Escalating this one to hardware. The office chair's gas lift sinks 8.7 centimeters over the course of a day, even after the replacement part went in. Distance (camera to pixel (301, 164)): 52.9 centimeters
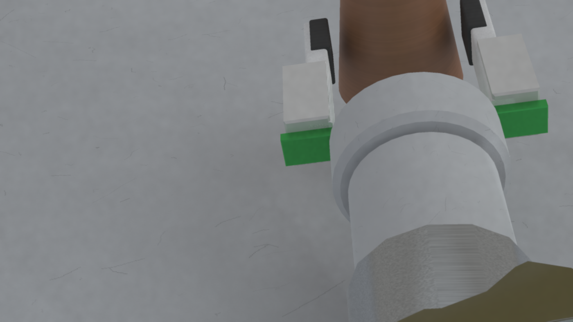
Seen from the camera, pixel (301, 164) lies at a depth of 52.9 centimeters.
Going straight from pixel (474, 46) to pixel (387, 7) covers 5.2 centimeters.
